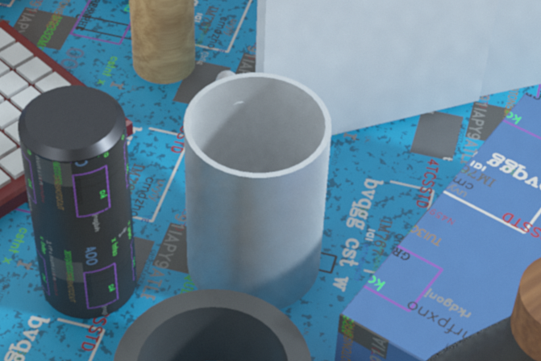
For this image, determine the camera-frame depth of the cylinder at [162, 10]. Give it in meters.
0.842 m.

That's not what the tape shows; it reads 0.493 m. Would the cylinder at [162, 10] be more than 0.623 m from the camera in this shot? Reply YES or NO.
NO.

